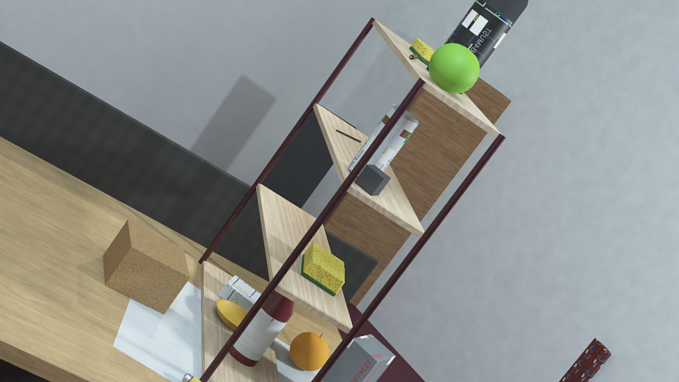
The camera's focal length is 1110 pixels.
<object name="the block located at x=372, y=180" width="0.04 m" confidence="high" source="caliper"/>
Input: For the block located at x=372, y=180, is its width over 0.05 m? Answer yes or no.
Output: no
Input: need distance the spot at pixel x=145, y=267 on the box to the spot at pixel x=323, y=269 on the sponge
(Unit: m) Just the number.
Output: 0.28
